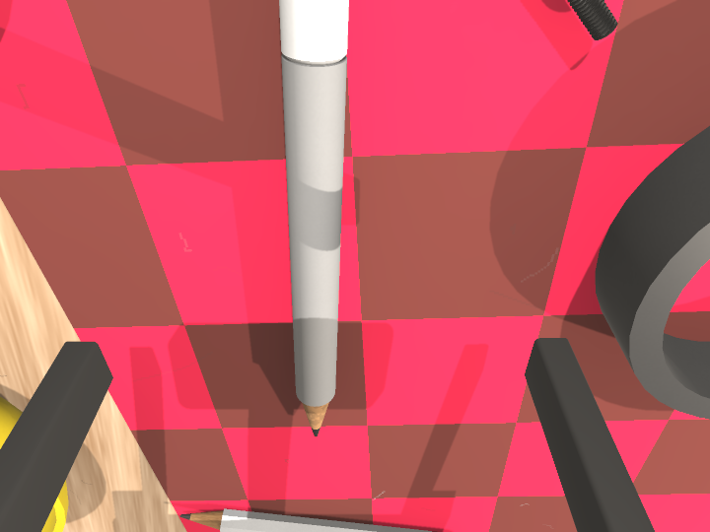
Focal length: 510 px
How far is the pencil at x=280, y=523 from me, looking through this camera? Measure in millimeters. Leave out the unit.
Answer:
230
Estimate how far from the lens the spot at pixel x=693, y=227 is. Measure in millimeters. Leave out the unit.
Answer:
107
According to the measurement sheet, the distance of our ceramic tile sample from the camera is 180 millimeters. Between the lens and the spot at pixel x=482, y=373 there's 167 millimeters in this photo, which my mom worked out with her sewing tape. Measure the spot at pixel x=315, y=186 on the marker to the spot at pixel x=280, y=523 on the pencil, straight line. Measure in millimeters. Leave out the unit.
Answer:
174
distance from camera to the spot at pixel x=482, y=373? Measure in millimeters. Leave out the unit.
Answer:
167
